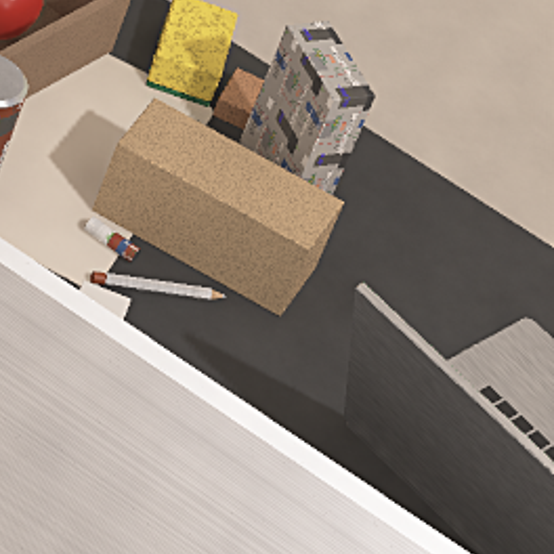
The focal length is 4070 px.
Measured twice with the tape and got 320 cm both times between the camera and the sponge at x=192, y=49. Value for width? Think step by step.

Depth ≈ 320.0 cm (as stated)
Opposite edges: (161, 39), (224, 60)
Apparent size = √((224 - 161)² + (60 - 39)²) = 66 px
Real size = depth · apparent size / focal length = 320.0 · 66 / 4070 = 5.2 cm
